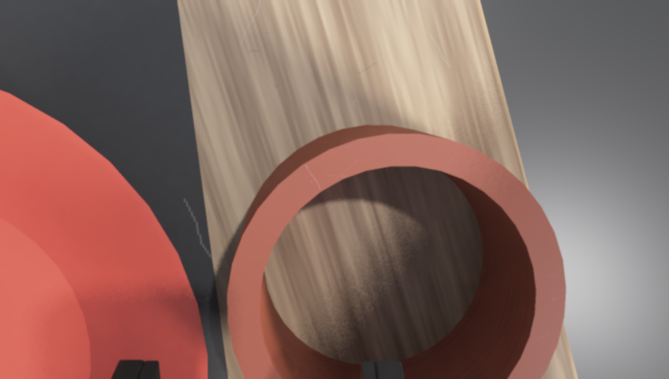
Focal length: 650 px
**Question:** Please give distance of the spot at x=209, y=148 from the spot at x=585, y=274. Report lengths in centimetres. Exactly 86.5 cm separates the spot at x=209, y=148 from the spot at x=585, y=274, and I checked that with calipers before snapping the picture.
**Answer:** According to the information above, 86.5 cm.

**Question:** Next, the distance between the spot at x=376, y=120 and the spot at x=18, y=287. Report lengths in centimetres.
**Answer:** I get 9.7 cm.

